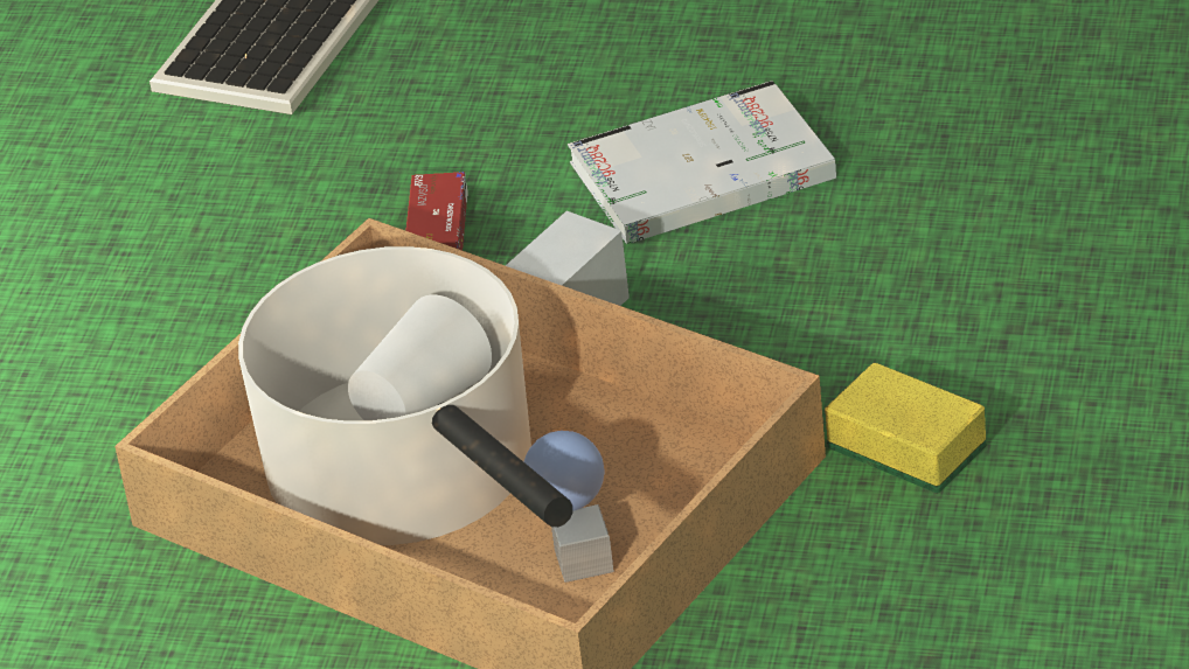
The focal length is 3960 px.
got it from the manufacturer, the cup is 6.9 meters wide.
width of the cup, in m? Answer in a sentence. 6.9 meters can't be right. It looks like about 0.06 meters.
